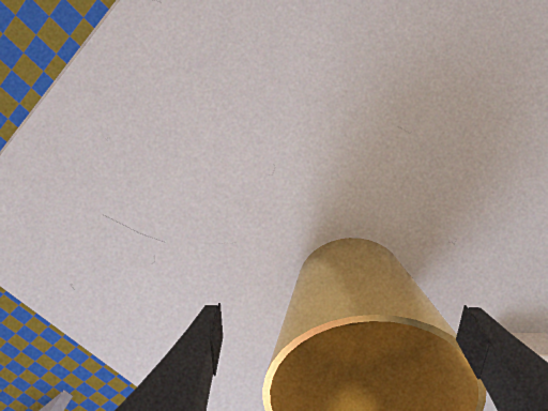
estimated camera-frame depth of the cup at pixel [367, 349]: 22.9 centimetres
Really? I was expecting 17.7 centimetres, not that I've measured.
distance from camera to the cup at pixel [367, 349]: 22.9 centimetres
